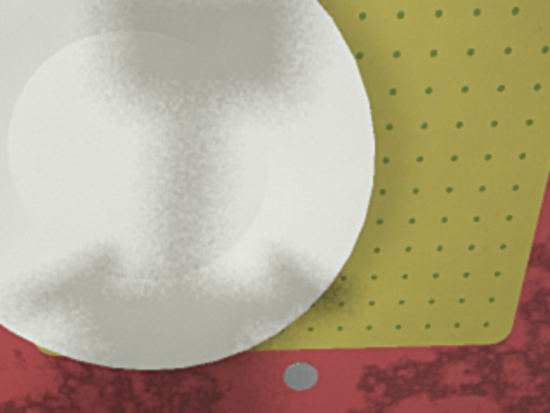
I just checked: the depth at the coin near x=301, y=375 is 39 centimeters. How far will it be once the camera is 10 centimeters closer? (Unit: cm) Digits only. 29
